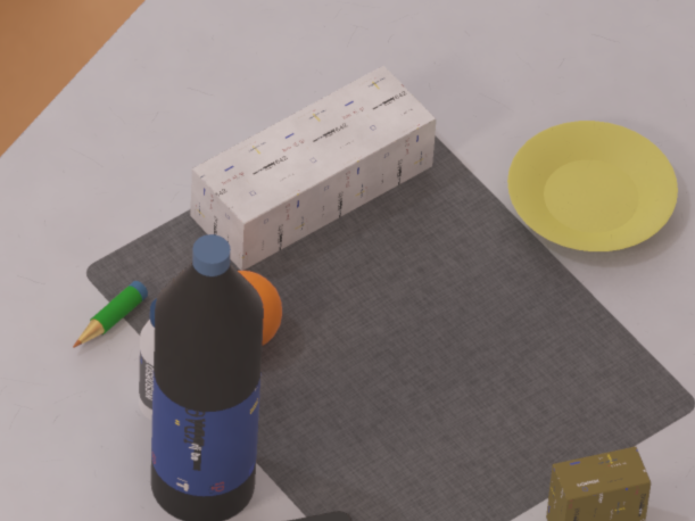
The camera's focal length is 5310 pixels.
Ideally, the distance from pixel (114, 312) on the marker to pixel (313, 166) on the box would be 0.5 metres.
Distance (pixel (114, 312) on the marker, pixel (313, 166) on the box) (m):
0.2
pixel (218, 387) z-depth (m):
4.3
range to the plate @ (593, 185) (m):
4.7
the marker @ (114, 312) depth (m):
4.6
